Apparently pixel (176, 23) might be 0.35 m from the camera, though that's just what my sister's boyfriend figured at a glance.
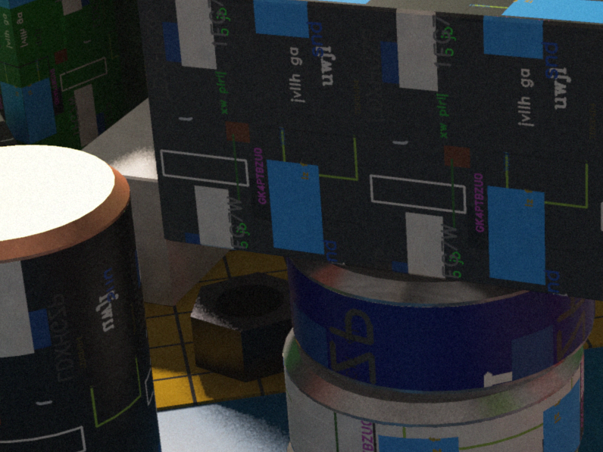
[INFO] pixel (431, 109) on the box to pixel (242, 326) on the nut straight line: 0.2 m
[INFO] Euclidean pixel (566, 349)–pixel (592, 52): 0.1 m
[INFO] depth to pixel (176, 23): 0.47 m
